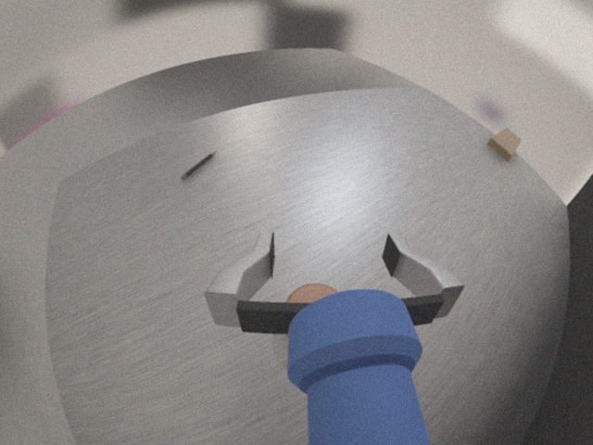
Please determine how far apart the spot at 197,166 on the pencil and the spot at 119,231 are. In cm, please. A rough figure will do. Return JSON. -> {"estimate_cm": 22}
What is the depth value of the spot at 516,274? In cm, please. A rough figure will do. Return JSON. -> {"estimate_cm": 36}
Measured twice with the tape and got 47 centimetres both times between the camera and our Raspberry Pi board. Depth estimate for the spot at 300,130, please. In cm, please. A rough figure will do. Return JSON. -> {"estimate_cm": 60}
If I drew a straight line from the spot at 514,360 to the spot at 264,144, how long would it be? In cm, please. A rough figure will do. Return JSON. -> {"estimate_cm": 74}
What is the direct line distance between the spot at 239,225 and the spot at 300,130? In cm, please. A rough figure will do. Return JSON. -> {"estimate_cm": 35}
